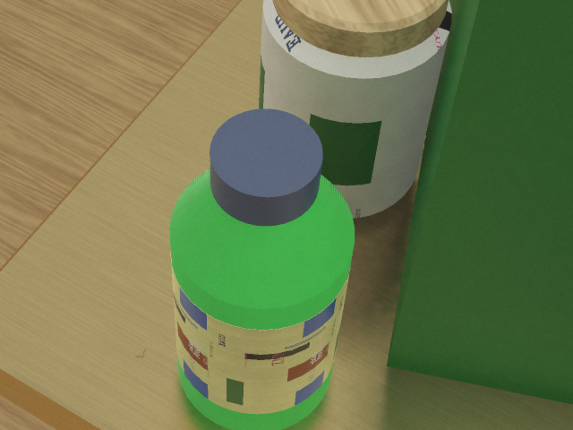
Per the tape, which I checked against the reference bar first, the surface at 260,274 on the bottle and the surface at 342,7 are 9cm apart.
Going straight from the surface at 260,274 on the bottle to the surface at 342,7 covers 9cm.
